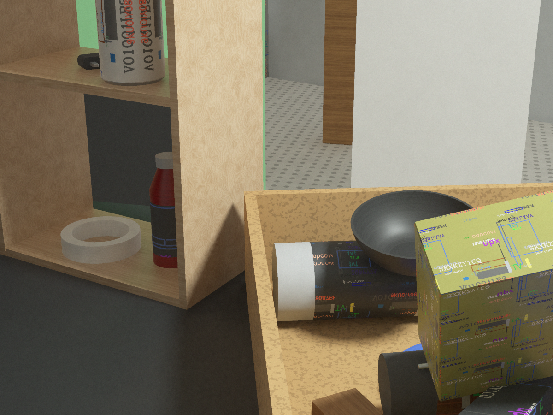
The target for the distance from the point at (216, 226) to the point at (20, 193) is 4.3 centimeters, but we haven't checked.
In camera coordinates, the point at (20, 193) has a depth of 114.2 centimeters.
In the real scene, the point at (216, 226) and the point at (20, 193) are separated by 30.1 centimeters, point to point.
